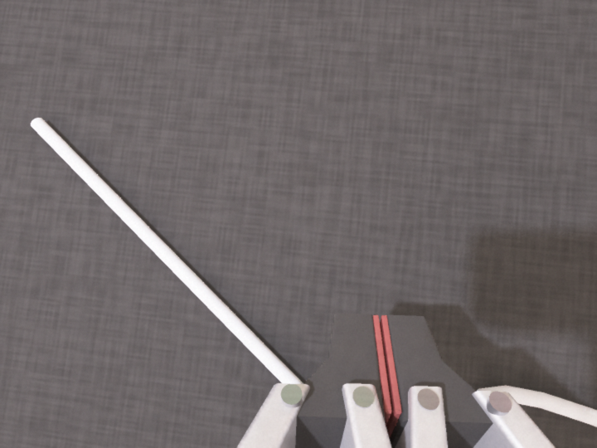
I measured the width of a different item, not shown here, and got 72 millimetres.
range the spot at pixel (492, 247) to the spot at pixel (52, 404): 177 millimetres.
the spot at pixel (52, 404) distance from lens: 158 millimetres.
